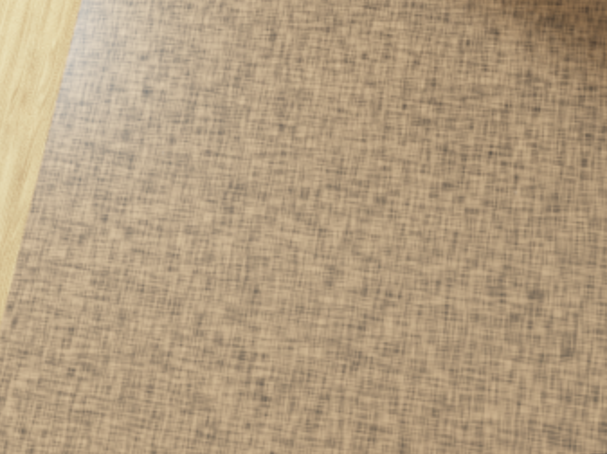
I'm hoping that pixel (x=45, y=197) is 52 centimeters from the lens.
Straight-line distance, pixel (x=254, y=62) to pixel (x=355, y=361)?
18.5 centimeters.

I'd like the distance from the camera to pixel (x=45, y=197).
44.4 centimeters.

